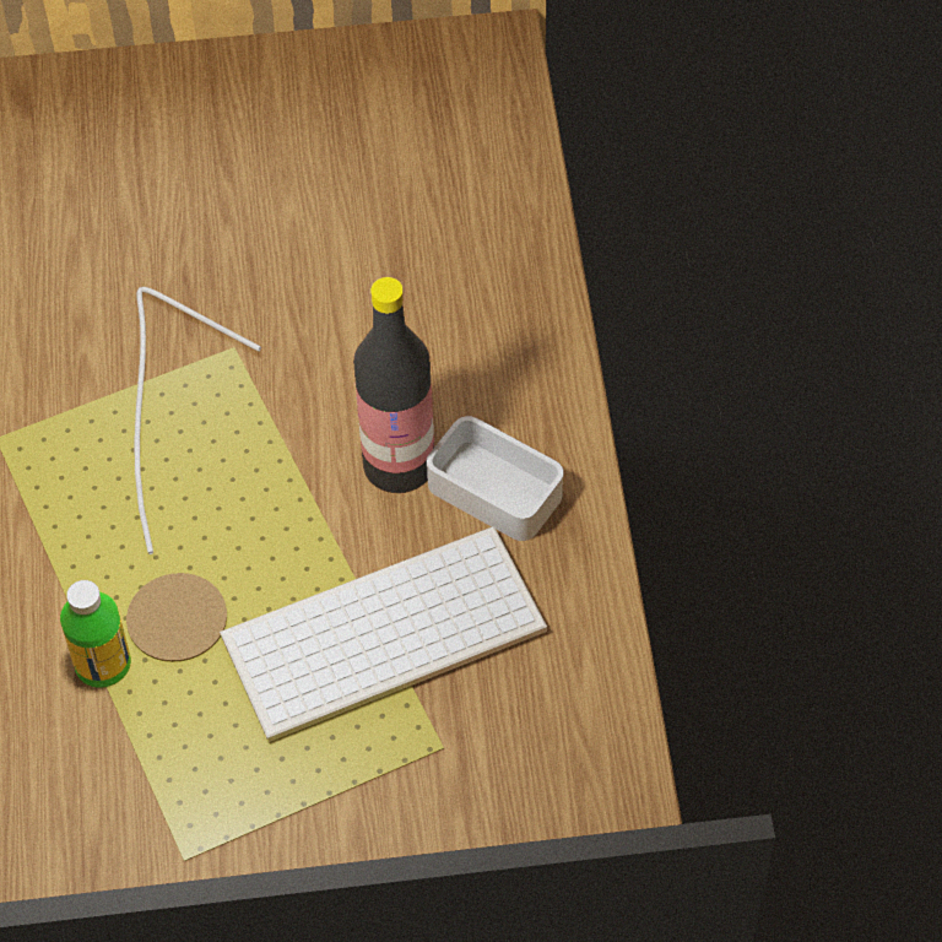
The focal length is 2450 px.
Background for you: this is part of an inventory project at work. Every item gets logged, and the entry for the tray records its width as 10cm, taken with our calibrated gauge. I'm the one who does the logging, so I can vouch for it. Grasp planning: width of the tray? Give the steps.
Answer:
Actual size ~ 10.0 cm (as stated)
Answer: 10.0 cm
